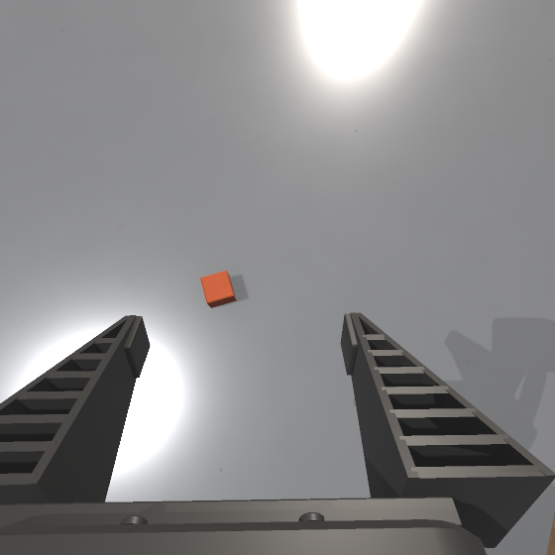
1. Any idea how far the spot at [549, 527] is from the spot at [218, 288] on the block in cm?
About 36.6 centimetres.
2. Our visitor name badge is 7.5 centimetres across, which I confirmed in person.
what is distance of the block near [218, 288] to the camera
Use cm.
Roughly 36.9 centimetres.
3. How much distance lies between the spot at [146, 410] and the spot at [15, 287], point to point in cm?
roughly 18.7 centimetres
